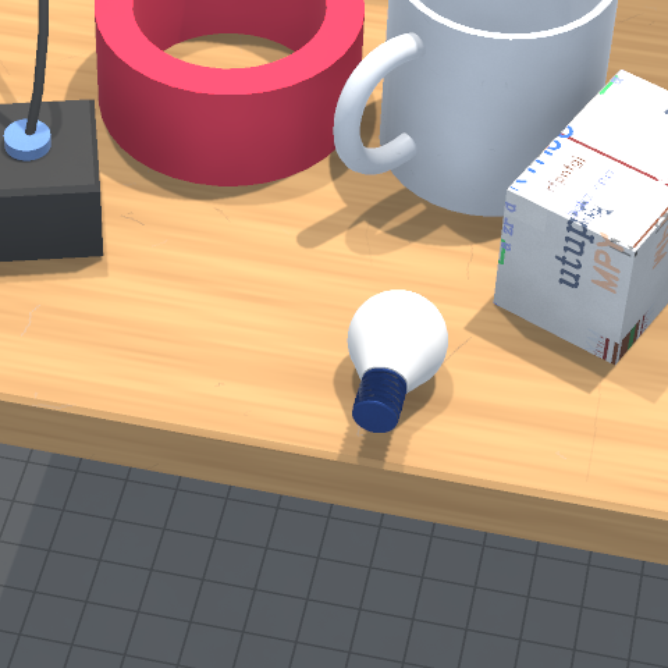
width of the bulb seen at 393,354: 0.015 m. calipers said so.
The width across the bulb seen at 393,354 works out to 0.015 m.
